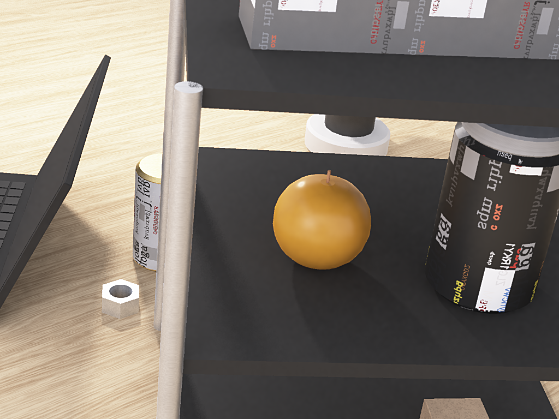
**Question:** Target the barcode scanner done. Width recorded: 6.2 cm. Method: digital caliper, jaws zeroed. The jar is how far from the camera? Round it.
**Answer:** Maybe 72 cm.

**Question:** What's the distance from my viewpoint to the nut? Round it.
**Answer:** It's roughly 106 cm from the lens.

